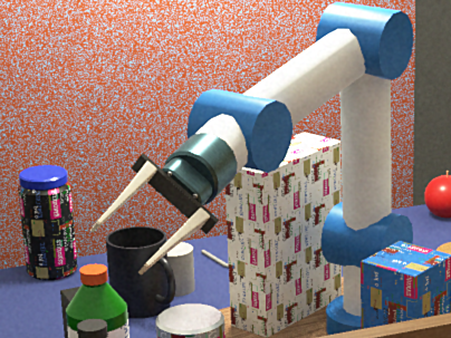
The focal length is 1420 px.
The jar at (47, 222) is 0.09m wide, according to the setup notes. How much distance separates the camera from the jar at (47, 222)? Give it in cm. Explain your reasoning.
Real span = 9.0 cm (from the question)
Opposite edges: (21, 225), (72, 220)
Apparent span = sqrt((72 - 21)**2 + (225 - 220)**2) = 51 px
Distance from the camera = focal length * real span / apparent span = 1420 * 9.0 / 51 = 250.6 cm
